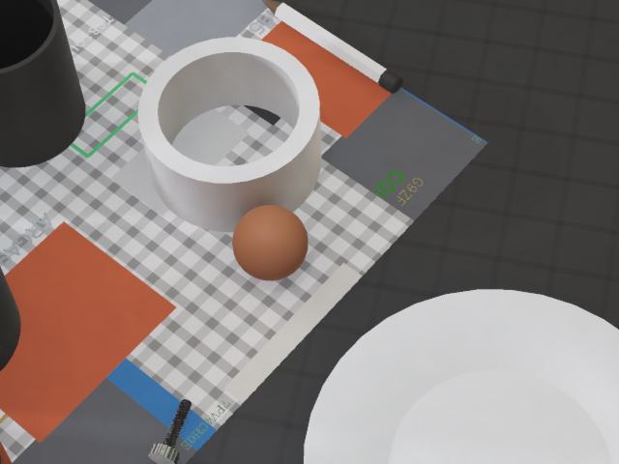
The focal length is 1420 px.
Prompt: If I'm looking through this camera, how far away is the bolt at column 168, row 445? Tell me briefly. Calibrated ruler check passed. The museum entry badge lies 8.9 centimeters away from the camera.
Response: 69.7 centimeters or so.

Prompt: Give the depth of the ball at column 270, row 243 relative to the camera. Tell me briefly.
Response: Maybe 72.4 centimeters.

